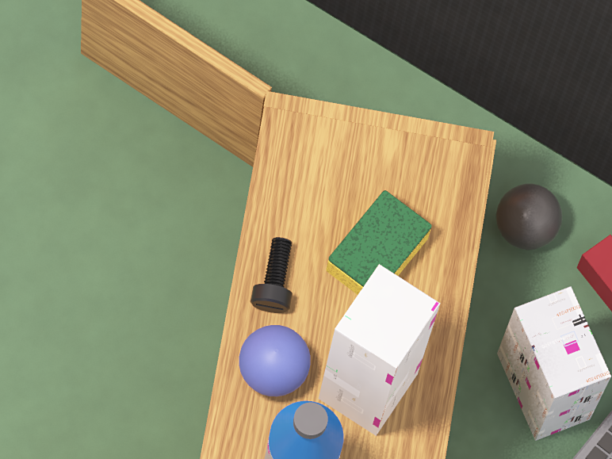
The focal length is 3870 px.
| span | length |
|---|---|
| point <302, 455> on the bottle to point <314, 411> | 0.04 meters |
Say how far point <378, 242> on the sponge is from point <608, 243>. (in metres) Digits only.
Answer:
0.25
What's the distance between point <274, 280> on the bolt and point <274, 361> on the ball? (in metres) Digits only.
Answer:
0.08
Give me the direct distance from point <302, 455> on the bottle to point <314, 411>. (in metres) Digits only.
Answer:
0.04
